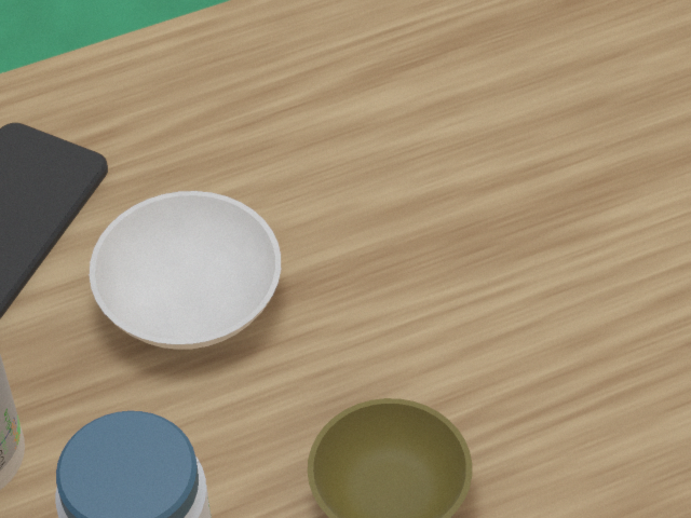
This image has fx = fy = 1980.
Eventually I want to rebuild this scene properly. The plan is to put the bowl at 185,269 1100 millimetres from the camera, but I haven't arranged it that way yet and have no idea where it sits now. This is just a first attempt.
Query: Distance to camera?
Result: 1069 millimetres.
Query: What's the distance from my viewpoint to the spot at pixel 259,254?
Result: 1057 millimetres.
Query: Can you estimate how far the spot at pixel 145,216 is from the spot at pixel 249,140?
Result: 93 millimetres.
